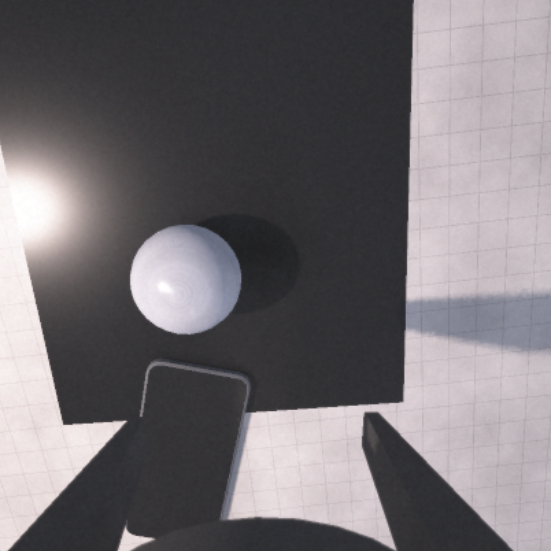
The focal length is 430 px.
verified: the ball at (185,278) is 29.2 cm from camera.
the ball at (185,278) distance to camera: 29.2 cm
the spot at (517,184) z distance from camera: 36.9 cm
